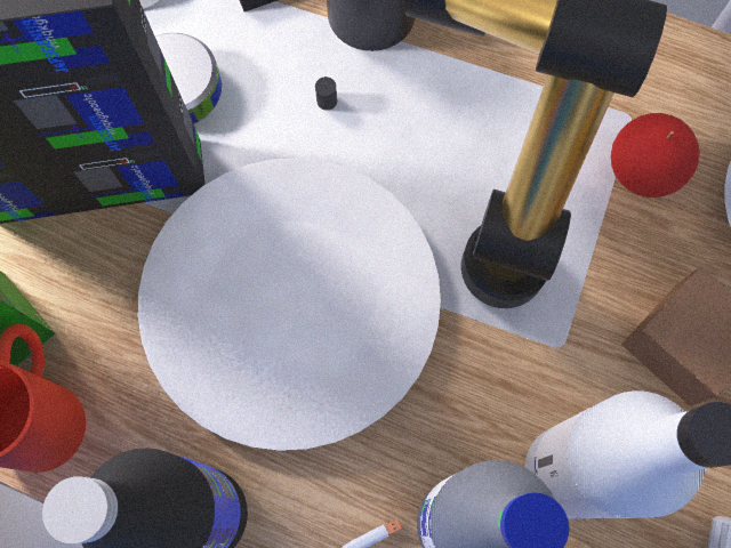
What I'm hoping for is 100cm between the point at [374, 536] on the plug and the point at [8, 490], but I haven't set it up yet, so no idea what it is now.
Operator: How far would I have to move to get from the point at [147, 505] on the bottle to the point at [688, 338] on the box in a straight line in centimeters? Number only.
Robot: 43.4
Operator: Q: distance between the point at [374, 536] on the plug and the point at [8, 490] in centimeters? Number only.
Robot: 113.3
